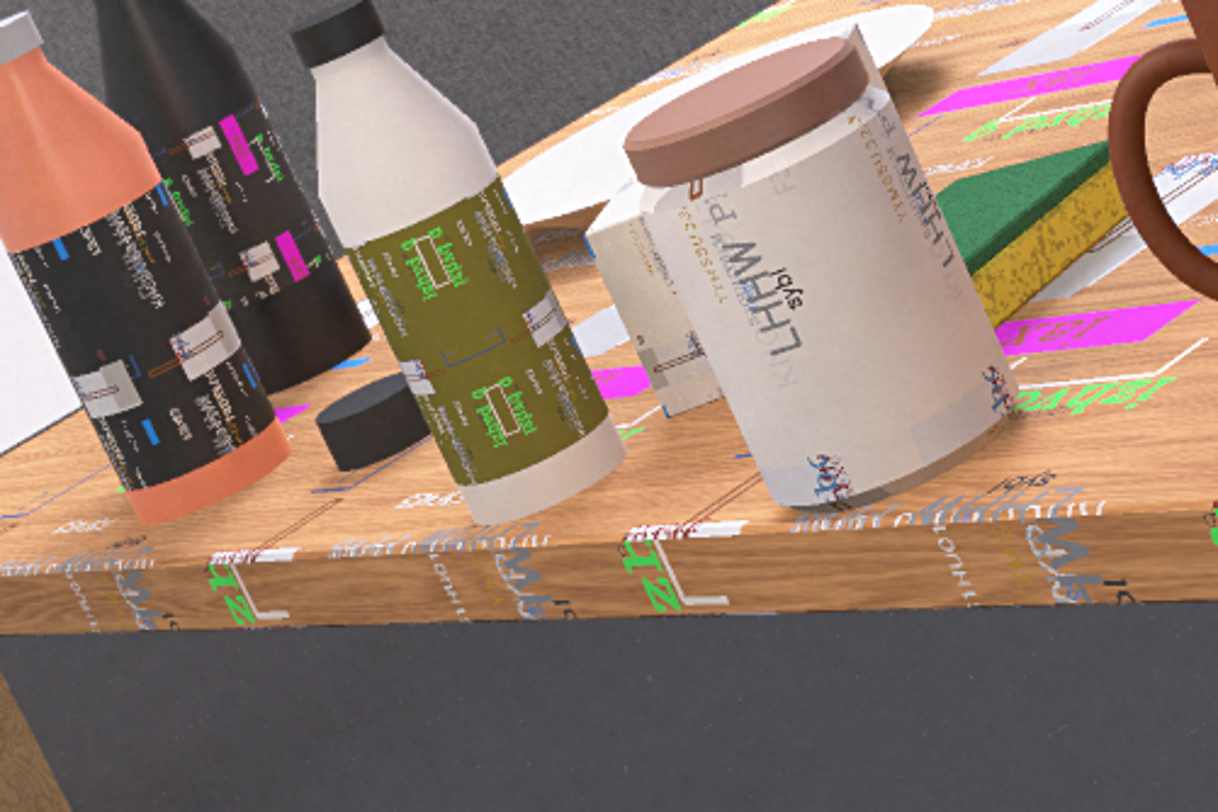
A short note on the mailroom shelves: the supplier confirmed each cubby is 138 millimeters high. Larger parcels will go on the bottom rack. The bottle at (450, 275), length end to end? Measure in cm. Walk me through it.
Depth ≈ 128.4 cm
Edge pixels: (325, 10), (558, 502)
Span in pixels = √((558 − 325)² + (502 − 10)²) = 544 px
Focal length ≈ 3960 px
Physical span = depth × span in pixels ÷ focal length = 128.4 × 544 ÷ 3960 = 17.6 cm
